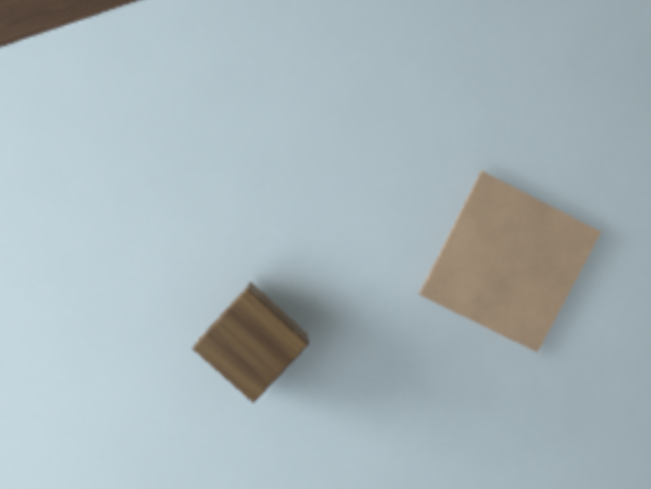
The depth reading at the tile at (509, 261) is 43.5 cm.
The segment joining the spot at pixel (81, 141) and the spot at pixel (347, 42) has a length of 14.2 cm.
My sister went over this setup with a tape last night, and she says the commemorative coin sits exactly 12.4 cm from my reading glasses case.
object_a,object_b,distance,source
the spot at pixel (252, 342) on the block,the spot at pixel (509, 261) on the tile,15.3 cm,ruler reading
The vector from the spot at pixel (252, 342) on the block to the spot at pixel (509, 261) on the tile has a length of 15.3 cm.
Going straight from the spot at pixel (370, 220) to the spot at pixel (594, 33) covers 15.8 cm.
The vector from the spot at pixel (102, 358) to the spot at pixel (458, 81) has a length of 25 cm.
